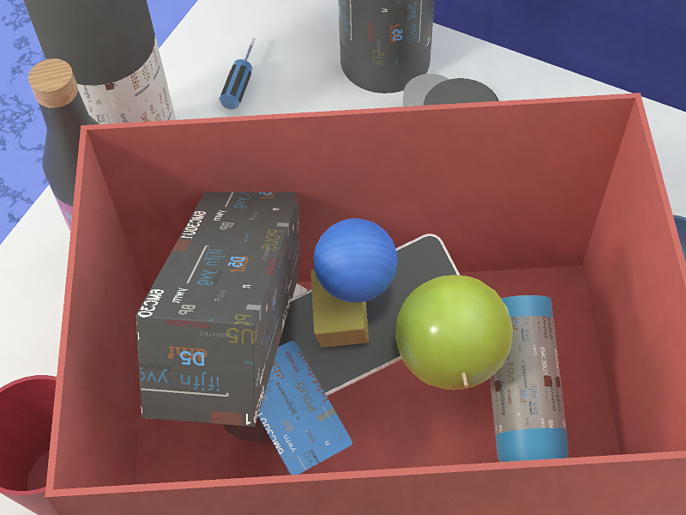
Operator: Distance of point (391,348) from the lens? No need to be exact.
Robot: 77 cm
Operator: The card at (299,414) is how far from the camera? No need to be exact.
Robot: 75 cm
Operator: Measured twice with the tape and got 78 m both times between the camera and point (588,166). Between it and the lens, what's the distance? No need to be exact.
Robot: 78 m can't be right. It looks like about 78 cm.
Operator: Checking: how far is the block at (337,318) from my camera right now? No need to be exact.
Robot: 73 cm
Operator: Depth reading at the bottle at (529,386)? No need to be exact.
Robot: 74 cm
